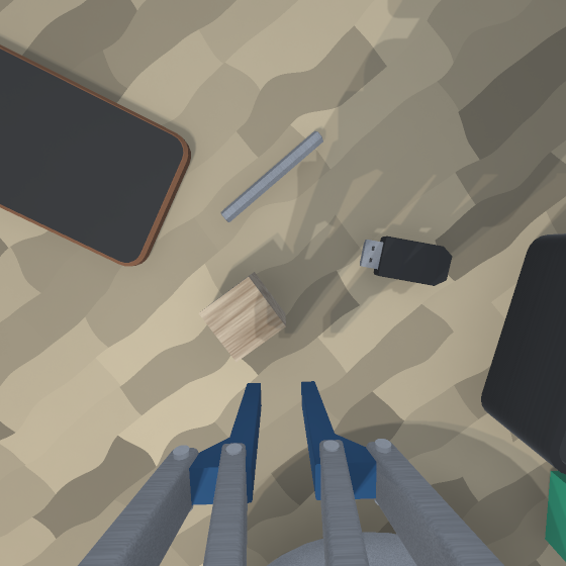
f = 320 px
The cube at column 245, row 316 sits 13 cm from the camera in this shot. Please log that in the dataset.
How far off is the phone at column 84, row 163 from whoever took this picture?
The z-distance from the camera to the phone at column 84, row 163 is 14.1 cm.

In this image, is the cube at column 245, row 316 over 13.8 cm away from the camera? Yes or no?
No.

